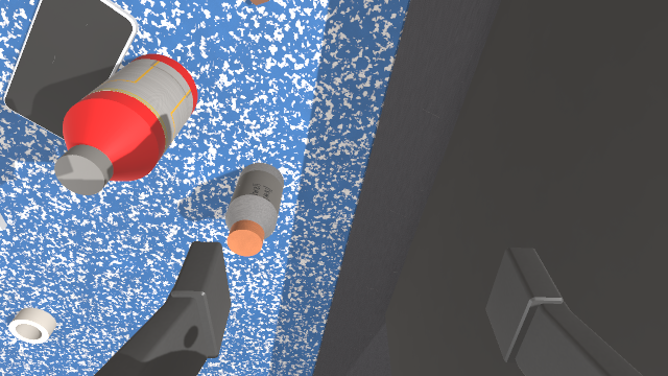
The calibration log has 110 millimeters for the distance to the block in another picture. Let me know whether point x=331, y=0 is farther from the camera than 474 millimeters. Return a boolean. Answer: false
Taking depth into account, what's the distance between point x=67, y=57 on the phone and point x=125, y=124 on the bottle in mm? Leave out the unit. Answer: 137
